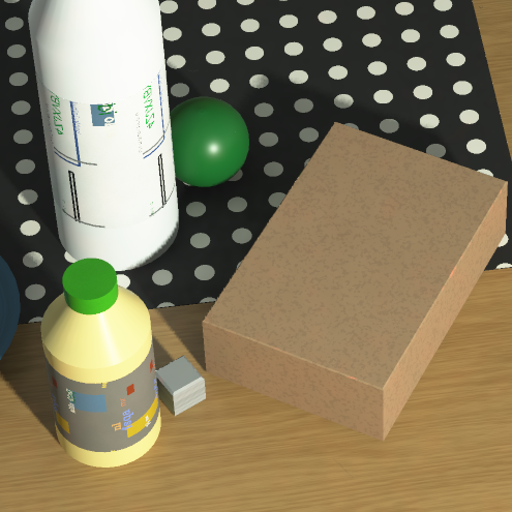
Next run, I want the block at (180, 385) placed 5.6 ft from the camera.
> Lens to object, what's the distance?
I'd say 5.2 ft.
